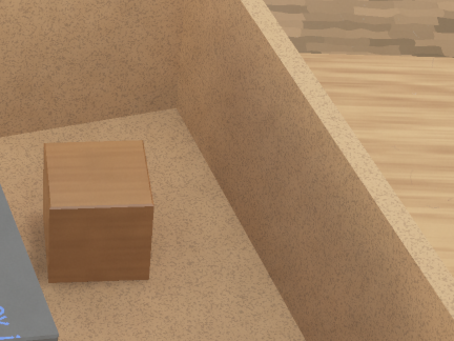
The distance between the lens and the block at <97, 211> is 72.2 cm.
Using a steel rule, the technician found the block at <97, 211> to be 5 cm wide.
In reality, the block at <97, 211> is 5 cm wide.
